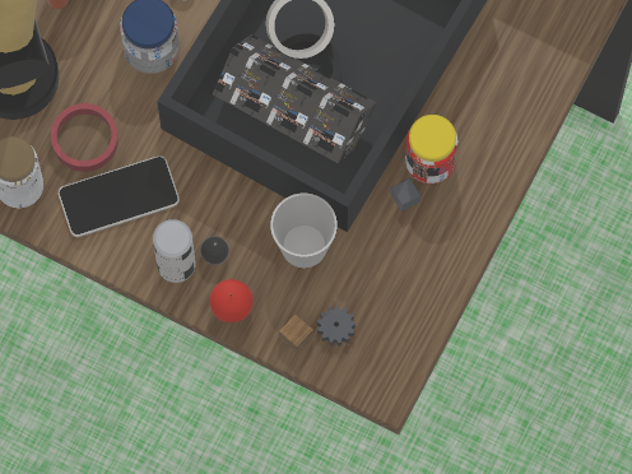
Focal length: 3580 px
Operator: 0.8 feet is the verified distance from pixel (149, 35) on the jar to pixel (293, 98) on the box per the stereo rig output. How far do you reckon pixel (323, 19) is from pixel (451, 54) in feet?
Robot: ~0.7 feet
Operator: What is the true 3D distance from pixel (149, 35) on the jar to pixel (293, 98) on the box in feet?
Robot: 0.8 feet
